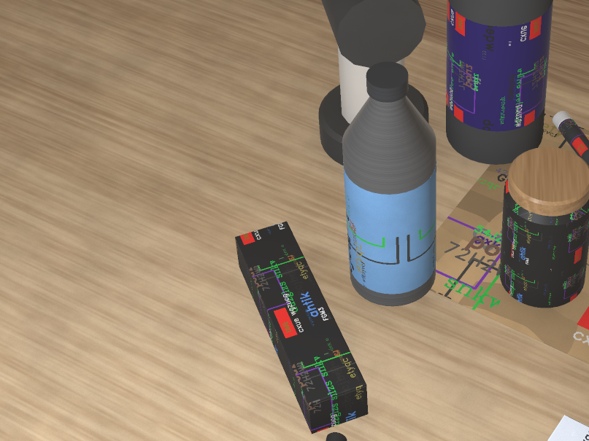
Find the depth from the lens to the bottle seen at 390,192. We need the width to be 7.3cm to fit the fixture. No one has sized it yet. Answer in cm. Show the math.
Physical size ≈ 6.8 cm
Opposite edges: (344, 183), (436, 183)
Size in the image = 436 - 344 = 92 px
Focal length ≈ 1320 px
Distance from the camera = focal length · physical size / size in the image = 1320 · 6.8 / 92 = 97.6 cm
